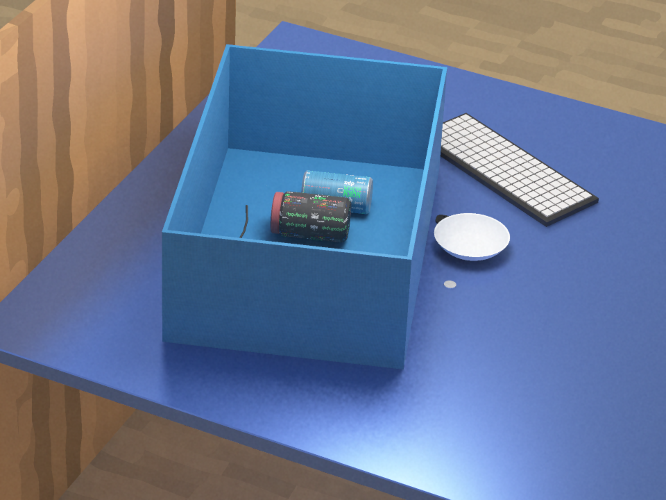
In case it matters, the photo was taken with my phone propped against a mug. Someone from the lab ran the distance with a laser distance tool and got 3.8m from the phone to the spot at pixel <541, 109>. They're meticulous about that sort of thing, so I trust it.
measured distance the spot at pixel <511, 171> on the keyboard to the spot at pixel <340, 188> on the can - 0.3m
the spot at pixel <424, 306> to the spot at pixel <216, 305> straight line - 0.3m
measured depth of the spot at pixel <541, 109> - 3.8m
